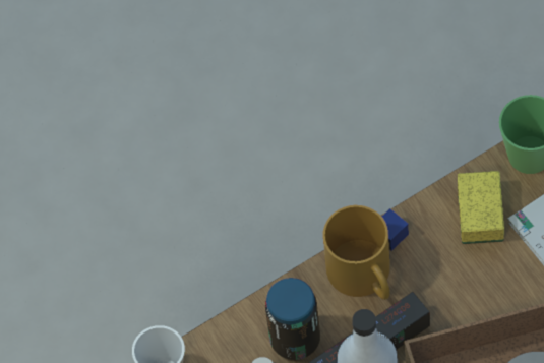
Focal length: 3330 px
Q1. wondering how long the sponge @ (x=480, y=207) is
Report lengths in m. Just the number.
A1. 0.1

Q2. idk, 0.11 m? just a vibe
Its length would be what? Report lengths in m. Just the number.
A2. 0.1

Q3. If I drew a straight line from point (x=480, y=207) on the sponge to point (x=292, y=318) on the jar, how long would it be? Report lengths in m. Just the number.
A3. 0.33

